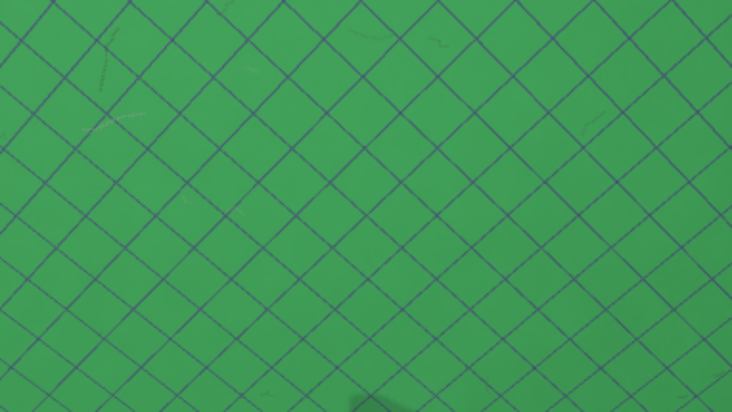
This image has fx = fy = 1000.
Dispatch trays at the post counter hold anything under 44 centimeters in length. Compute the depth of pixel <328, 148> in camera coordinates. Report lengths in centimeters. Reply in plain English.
That's 17.2 centimeters.
